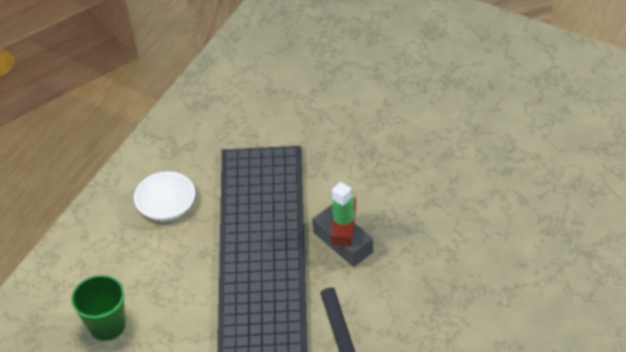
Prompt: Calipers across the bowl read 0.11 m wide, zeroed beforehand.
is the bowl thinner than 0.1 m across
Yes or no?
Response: no

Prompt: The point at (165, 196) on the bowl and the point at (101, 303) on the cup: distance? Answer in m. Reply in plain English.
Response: Straight line: 0.28 m.

